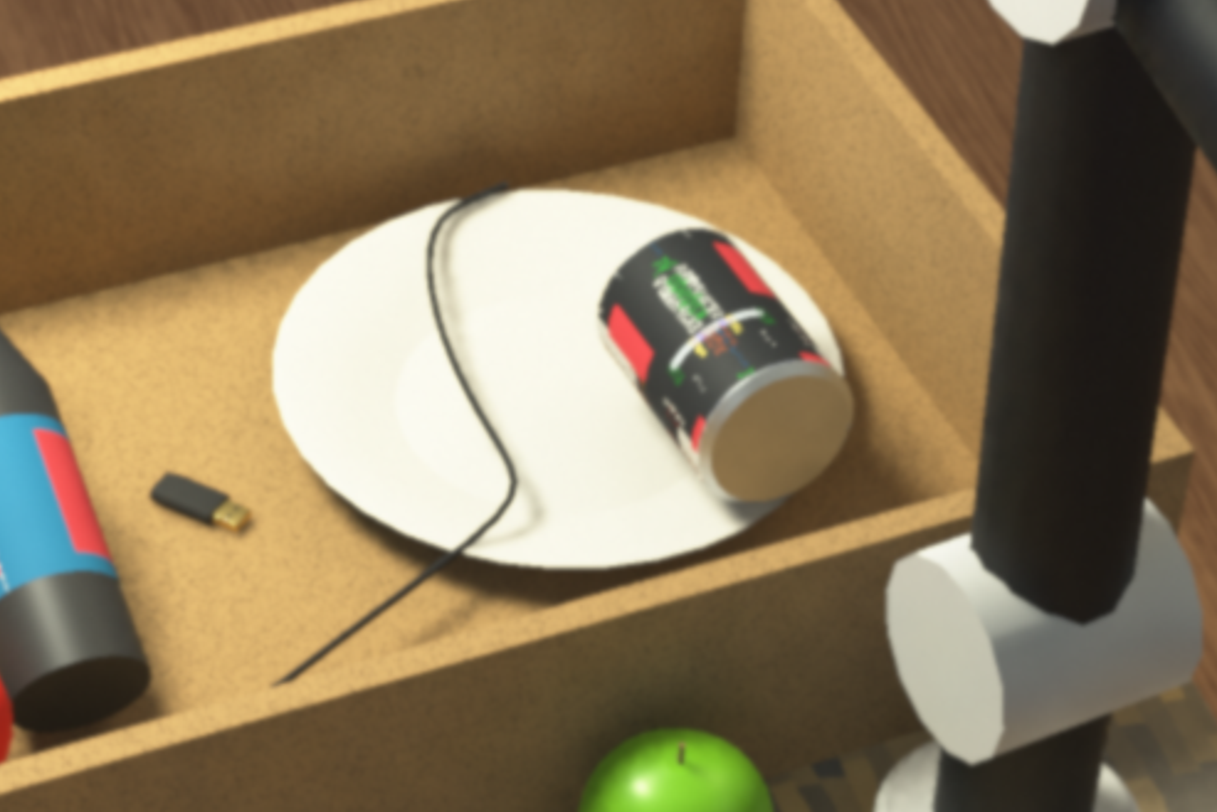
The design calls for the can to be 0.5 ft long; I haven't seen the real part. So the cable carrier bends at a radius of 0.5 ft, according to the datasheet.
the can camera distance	5.6 ft
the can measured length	0.4 ft
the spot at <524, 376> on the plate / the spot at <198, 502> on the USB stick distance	0.6 ft
